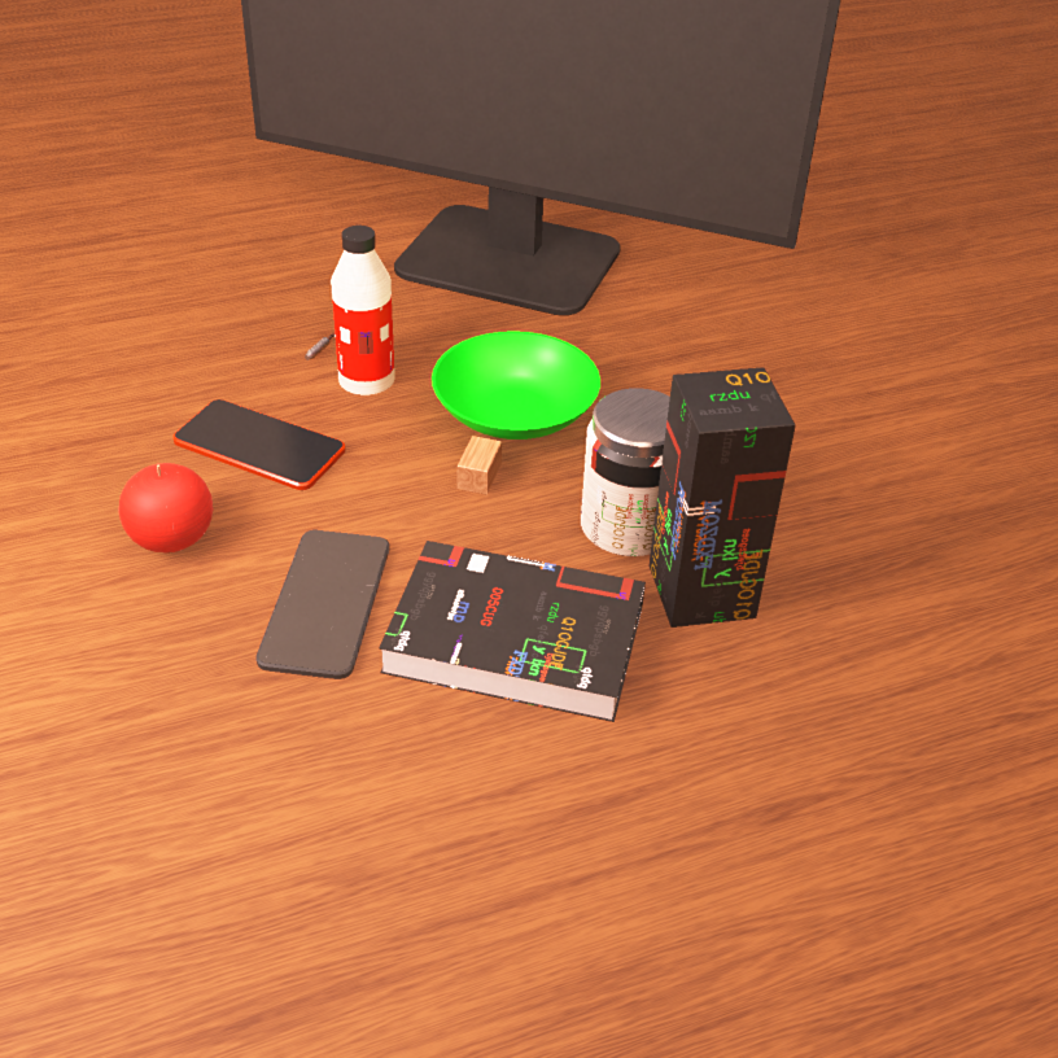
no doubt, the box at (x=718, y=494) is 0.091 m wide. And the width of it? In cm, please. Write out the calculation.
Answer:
Real size = 9.1 cm (from the question)
So the width is 9.1 cm.
